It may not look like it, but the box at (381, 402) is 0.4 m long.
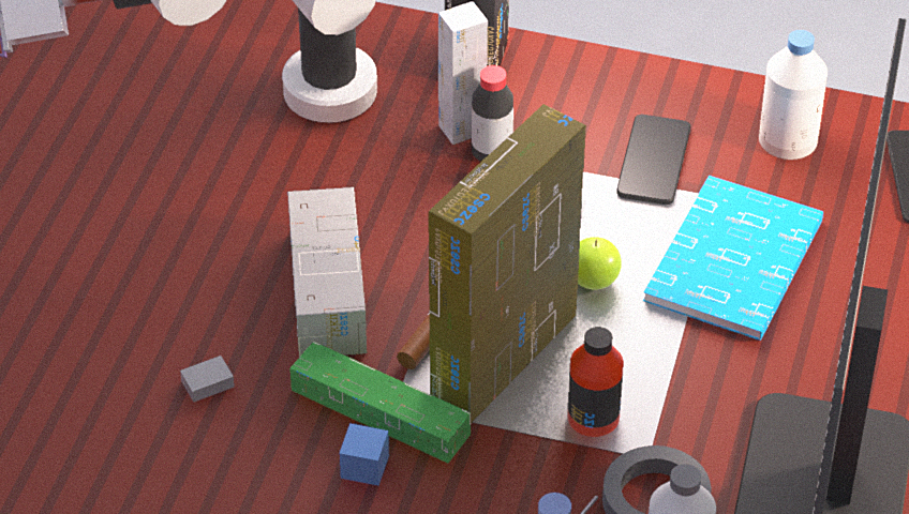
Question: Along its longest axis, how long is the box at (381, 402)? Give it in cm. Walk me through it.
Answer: True size ≈ 40.0 cm, as given
Answer: 40.0 cm
